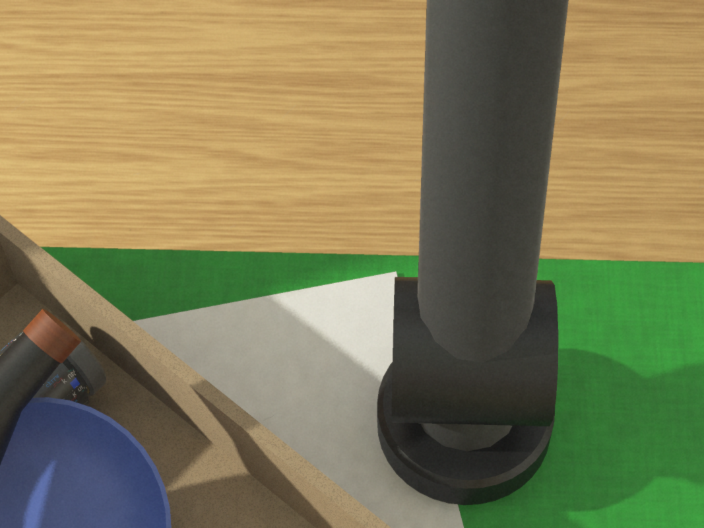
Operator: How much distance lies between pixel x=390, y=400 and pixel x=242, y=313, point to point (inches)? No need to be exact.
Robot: 6in
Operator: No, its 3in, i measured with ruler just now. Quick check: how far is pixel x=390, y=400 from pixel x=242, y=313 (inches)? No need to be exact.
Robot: 3in
